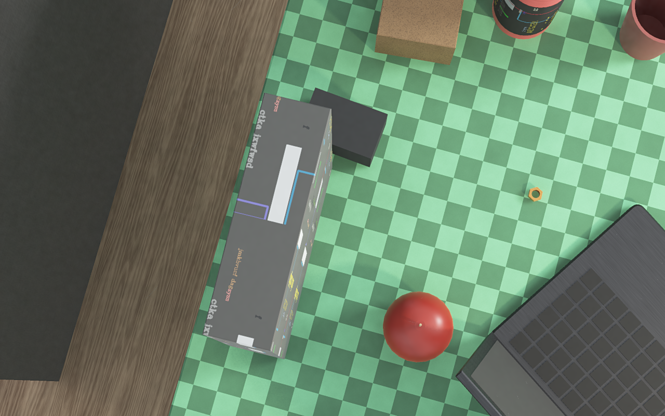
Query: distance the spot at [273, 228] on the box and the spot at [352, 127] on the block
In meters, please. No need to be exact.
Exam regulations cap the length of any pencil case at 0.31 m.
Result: around 0.28 m
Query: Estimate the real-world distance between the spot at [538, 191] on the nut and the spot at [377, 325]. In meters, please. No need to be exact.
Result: around 0.21 m
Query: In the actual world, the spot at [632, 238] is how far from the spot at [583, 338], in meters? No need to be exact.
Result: around 0.11 m
